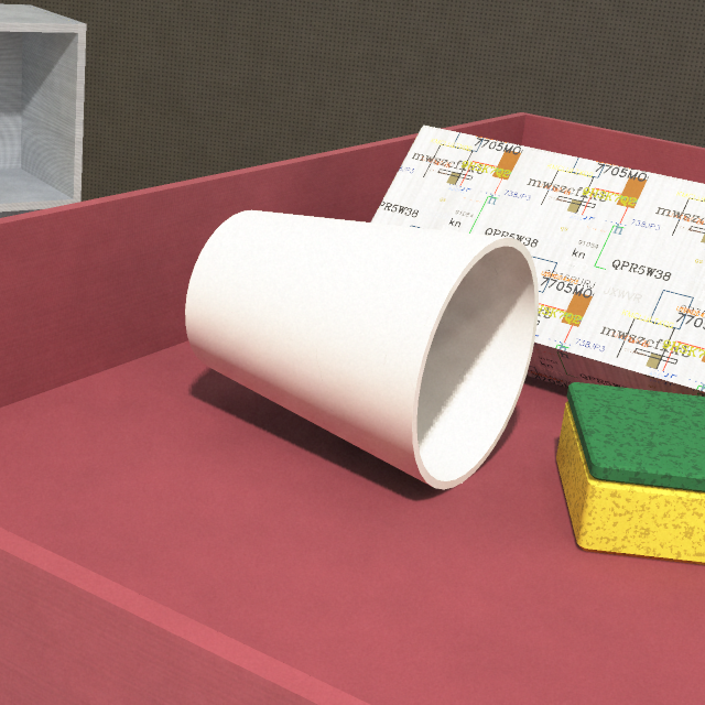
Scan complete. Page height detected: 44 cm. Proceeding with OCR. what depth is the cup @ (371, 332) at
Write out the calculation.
Actual size ≈ 7.7 cm
Edges: (347, 441), (371, 223)
Size in pixels = √((371 − 347)² + (441 − 223)²) = 219 px
Focal length ≈ 1290 px
Depth = focal length × actual size / size in pixels = 1290 × 7.7 / 219 = 45.4 cm
